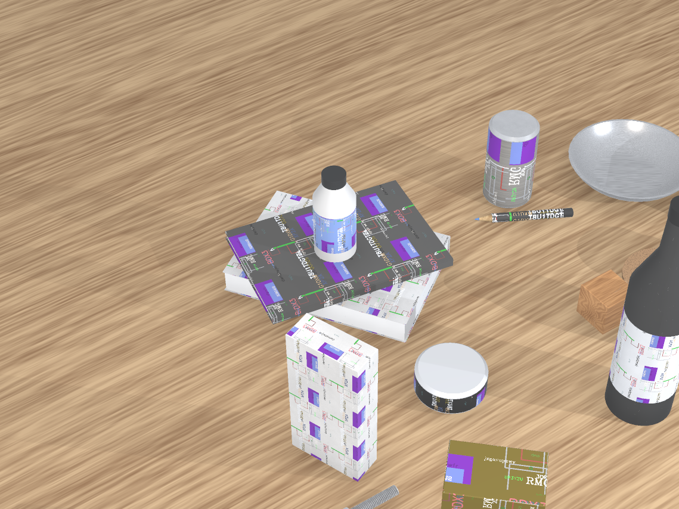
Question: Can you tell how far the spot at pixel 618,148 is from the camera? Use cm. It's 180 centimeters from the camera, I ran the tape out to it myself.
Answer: 180 centimeters

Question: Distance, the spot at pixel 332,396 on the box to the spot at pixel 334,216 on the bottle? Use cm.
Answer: 29 centimeters

